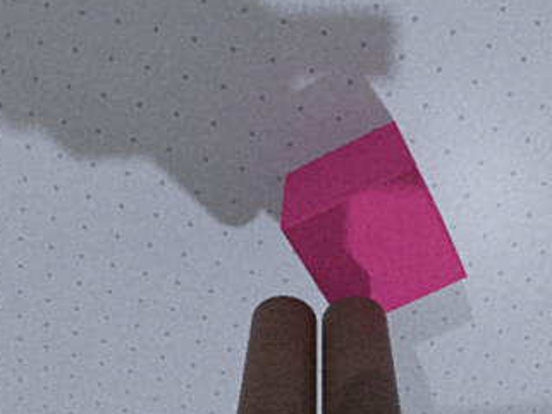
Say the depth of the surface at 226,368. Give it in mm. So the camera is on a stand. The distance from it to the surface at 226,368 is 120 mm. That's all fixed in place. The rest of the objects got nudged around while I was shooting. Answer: 120 mm, going by the figure you gave.
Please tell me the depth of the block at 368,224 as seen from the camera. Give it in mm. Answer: The depth is 81 mm.
